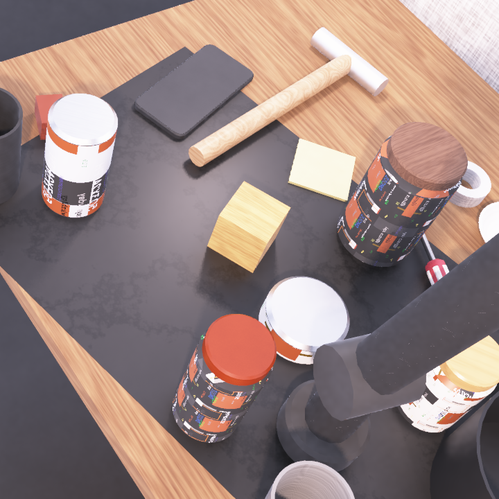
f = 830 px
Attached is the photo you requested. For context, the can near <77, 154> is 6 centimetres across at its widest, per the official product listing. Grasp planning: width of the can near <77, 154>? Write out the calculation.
Real span = 6.0 cm (your figure)
There's nothing to calculate: the width is 6.0 cm.
